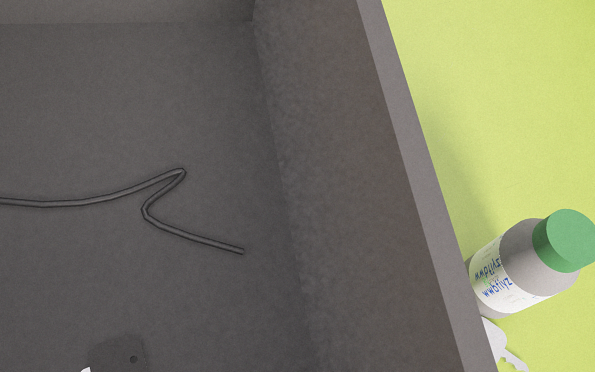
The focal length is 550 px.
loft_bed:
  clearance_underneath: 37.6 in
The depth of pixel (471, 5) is 18.3 in.
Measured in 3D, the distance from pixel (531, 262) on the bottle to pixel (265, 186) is 6.3 in.
